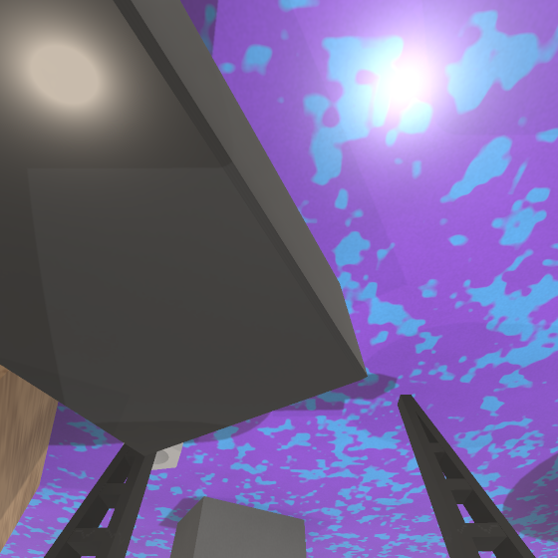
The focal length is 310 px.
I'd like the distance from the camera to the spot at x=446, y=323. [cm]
8.9
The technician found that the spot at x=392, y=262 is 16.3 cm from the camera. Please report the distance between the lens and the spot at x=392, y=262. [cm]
16.3
